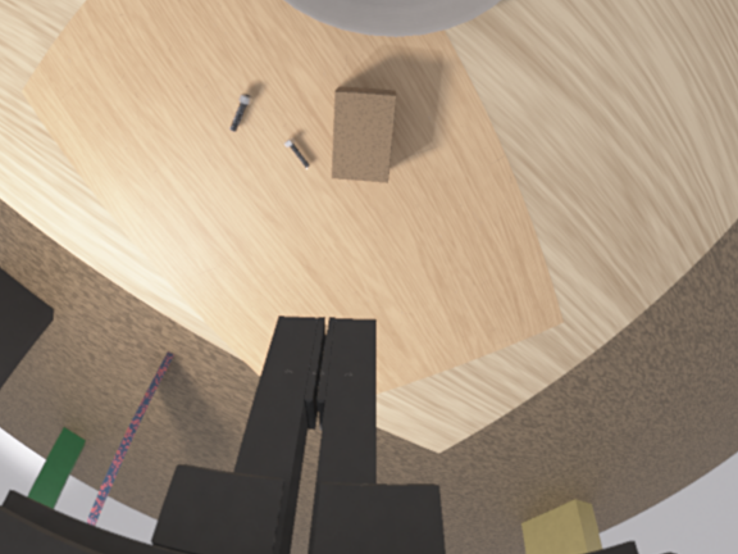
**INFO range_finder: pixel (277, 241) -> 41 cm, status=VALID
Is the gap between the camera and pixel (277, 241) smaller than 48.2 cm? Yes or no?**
Yes

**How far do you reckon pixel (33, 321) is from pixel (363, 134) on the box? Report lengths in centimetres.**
187.3 cm

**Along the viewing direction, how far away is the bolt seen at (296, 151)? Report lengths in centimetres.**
34.6 cm

